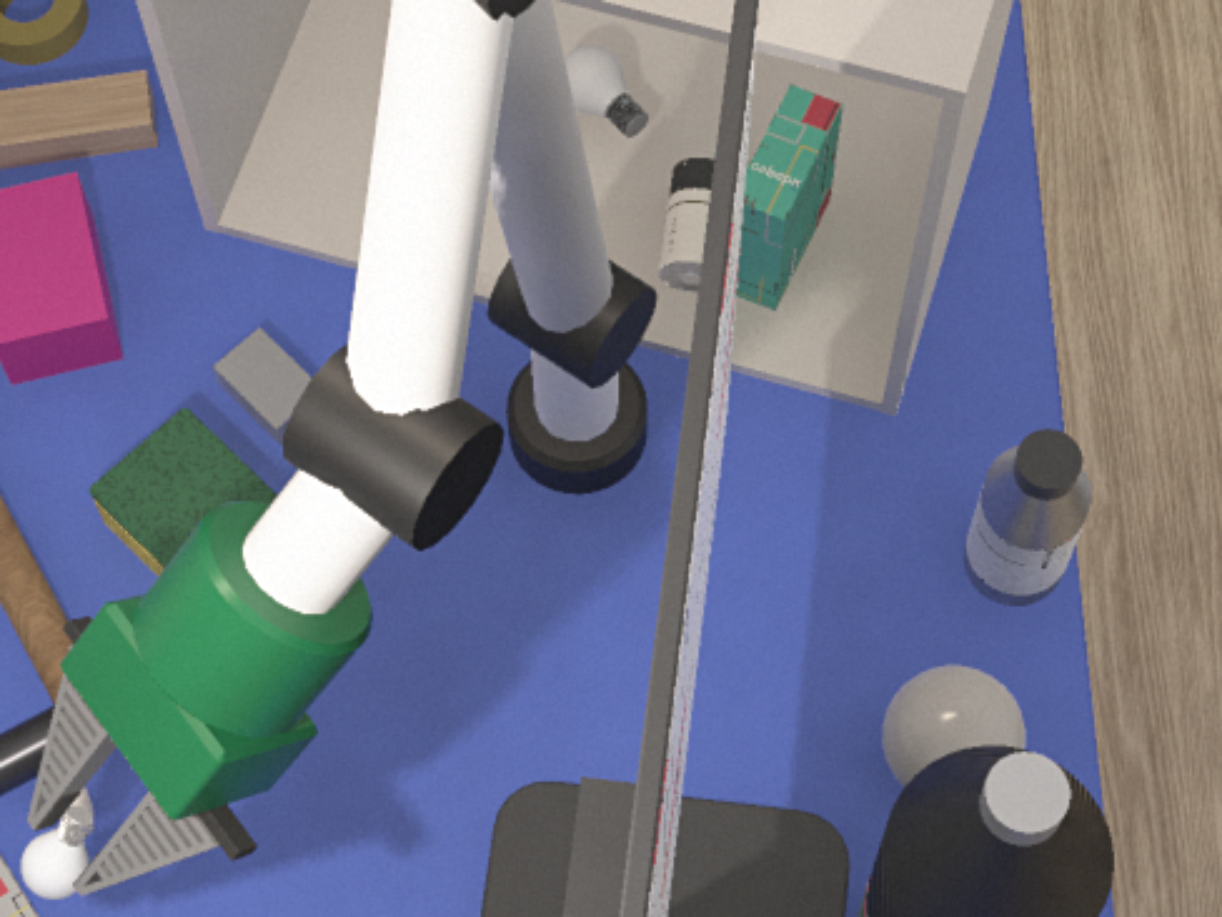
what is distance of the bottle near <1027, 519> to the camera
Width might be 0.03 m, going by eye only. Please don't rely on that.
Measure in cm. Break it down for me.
Actual size ≈ 4.7 cm
Opposite edges: (980, 501), (1078, 533)
Size in pixels = √((1078 − 980)² + (533 − 501)²) = 103 px
Focal length ≈ 2600 px
Distance = focal length × actual size ÷ size in pixels = 2600 × 4.7 ÷ 103 = 118.6 cm
